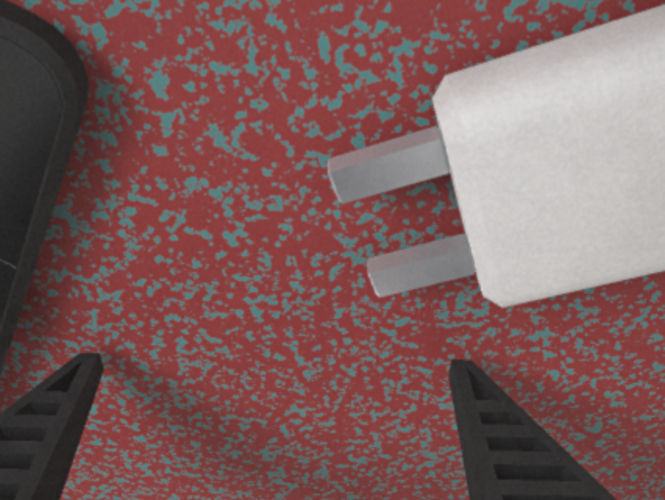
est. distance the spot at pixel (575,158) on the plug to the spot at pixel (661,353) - 7.4 cm
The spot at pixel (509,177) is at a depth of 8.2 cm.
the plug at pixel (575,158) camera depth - 8 cm
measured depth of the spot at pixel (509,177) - 8.2 cm
